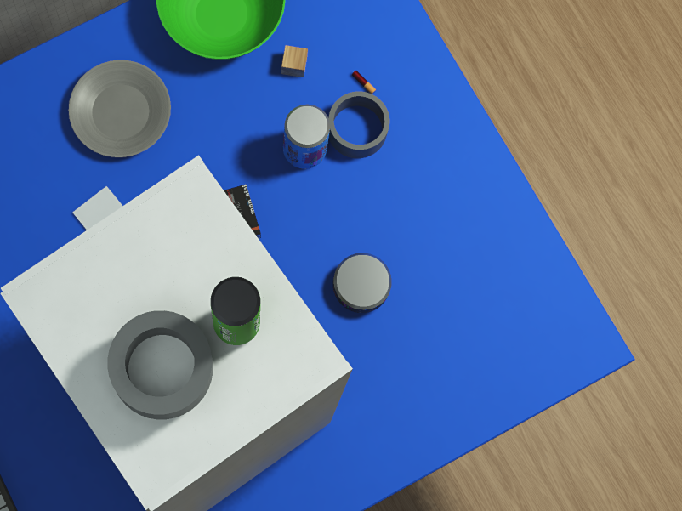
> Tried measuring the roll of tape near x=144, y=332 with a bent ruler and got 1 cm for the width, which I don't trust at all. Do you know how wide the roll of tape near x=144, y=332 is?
The width across the roll of tape near x=144, y=332 works out to 11 cm.
